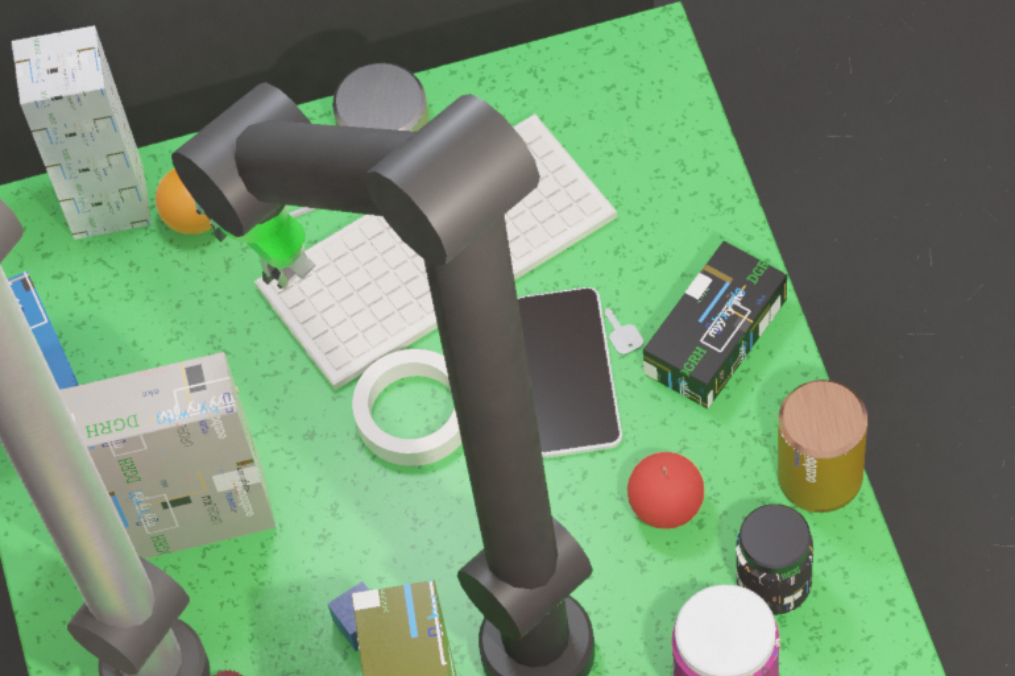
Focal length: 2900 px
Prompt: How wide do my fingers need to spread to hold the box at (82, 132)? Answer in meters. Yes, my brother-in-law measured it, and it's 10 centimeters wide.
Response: 0.1 meters

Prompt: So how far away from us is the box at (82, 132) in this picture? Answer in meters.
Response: 3.07 meters

